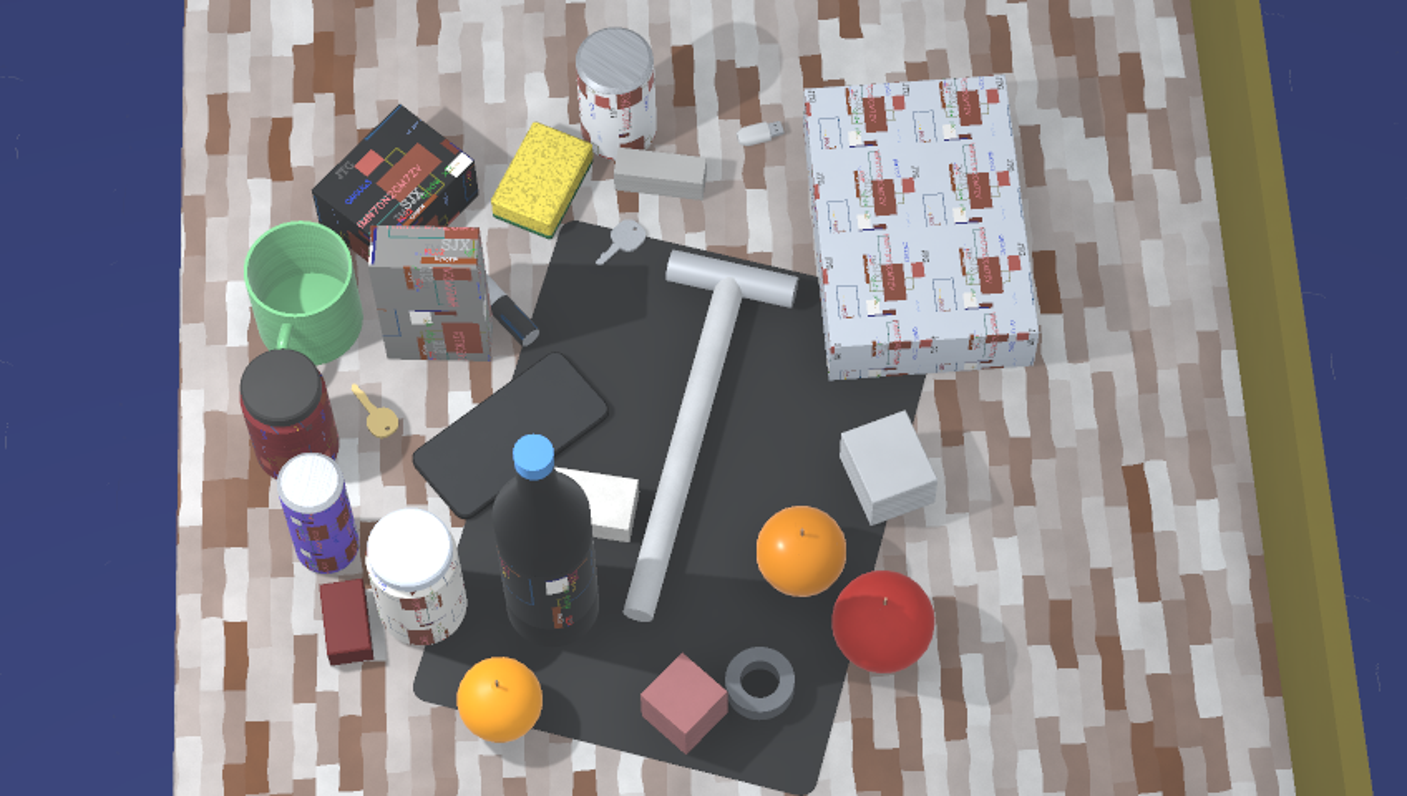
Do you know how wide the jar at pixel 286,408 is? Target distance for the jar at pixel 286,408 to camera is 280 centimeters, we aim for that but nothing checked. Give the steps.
Distance from the camera ~ 277.7 cm
Edge pixels: (245, 422), (328, 397)
Span in pixels = sqrt((328 - 245)**2 + (422 - 397)**2) = 87 px
Focal length ~ 3440 px
Actual span = distance from the camera * span in pixels / focal length = 277.7 * 87 / 3440 = 7.0 cm
